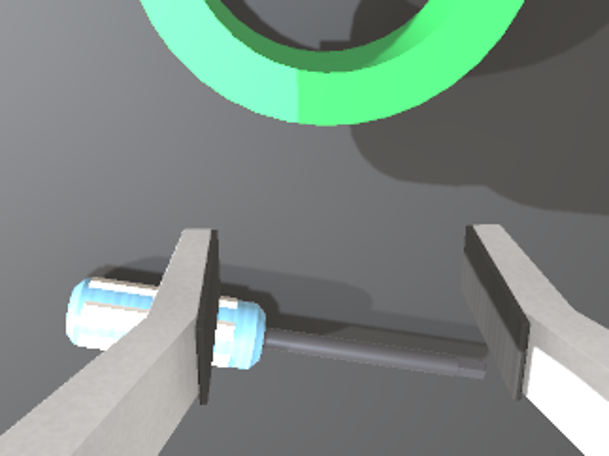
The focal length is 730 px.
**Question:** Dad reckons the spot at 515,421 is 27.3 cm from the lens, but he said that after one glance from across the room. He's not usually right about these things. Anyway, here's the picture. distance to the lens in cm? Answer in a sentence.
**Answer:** The depth of the spot at 515,421 is 28 cm.

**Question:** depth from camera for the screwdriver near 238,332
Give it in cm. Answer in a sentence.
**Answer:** Measured from the camera, the screwdriver near 238,332 is 23.3 cm away.

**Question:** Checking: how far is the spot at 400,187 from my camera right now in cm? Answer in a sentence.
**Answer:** The distance between the lens and the spot at 400,187 is 23.4 cm.

